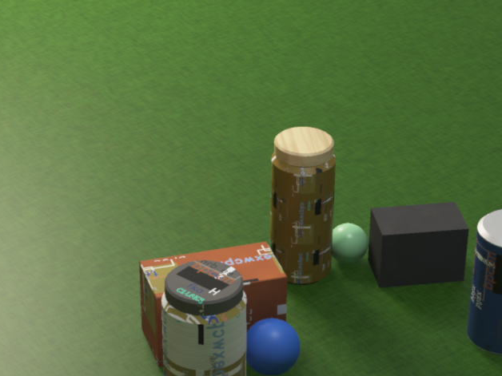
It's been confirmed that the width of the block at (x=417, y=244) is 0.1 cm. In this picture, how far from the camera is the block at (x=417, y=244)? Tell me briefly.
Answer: Somewhere near 1.51 meters.
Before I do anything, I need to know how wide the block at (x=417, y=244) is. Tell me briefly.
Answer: I think there's been a mix-up: it looks like 0.1 meters, not 0.1 cm.
